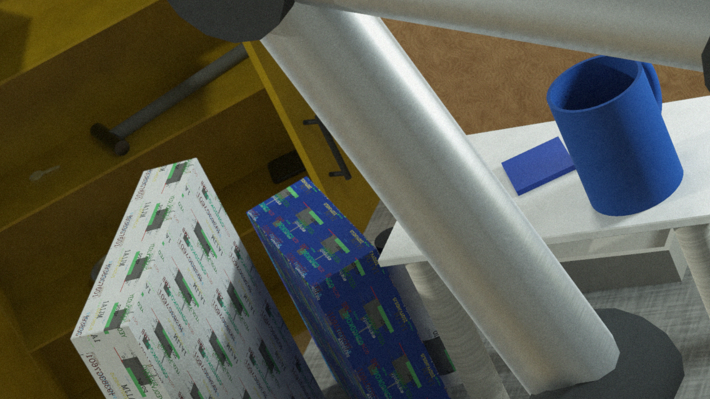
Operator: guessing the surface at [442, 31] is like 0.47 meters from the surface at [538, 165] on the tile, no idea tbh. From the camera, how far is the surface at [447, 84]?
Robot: 2.23 meters.
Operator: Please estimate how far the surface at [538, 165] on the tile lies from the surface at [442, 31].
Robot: 0.5 meters.
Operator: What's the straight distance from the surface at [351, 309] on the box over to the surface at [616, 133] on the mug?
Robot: 0.32 meters.
